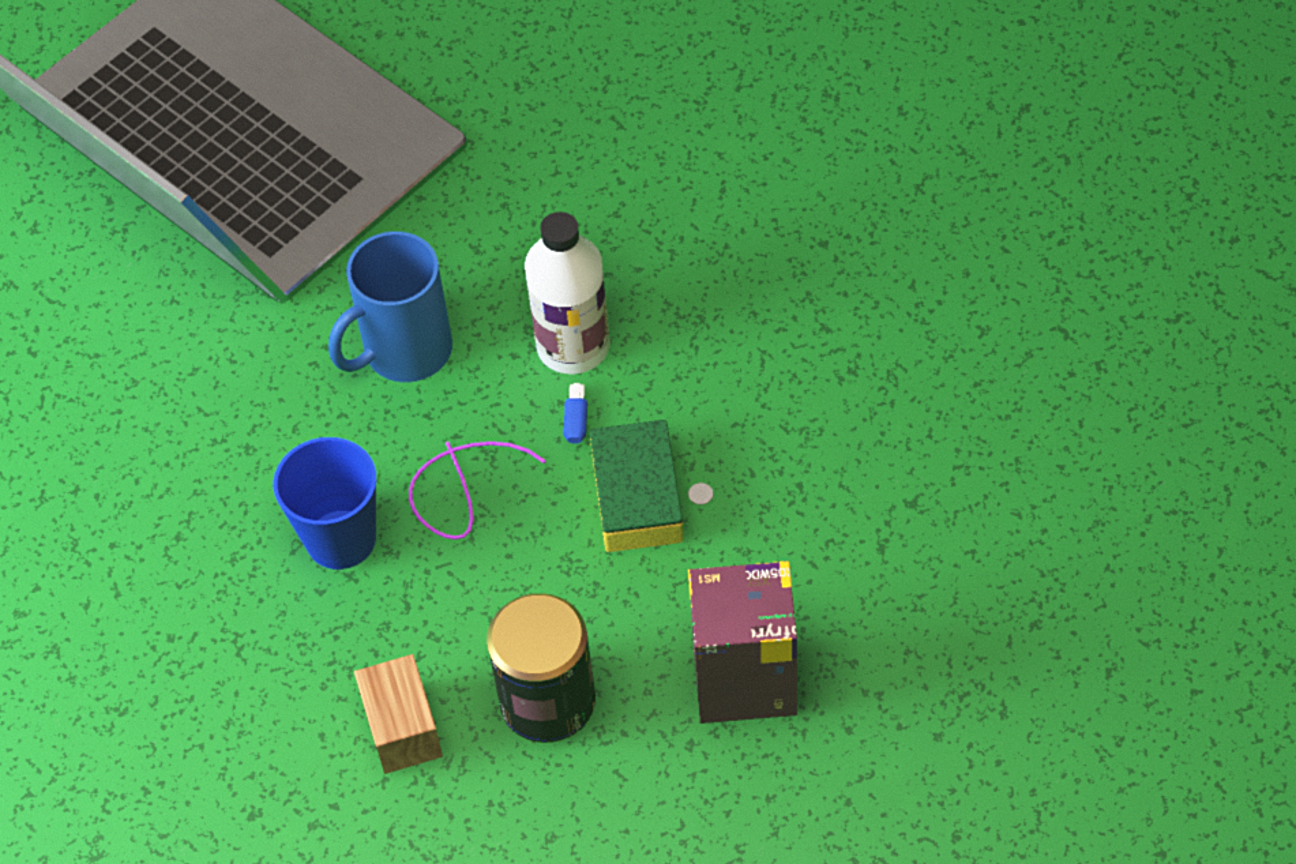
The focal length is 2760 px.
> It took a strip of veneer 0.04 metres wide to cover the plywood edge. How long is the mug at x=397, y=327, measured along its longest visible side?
Around 0.12 metres.
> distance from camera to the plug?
Around 2.25 metres.
